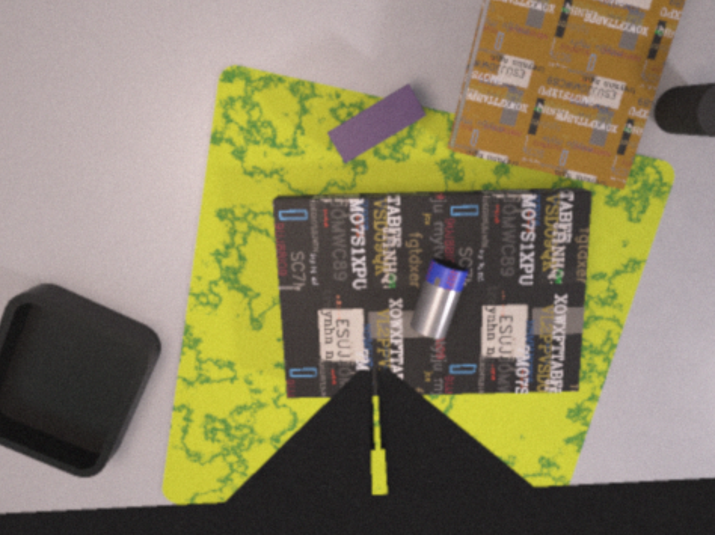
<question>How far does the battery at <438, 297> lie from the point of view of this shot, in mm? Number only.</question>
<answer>394</answer>
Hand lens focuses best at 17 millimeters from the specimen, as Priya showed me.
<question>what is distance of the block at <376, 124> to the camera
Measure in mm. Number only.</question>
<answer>385</answer>
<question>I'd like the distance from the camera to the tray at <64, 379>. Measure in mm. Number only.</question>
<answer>470</answer>
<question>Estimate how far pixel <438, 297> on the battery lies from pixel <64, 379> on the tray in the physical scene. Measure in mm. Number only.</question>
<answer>302</answer>
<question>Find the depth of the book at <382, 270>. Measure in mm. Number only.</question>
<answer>417</answer>
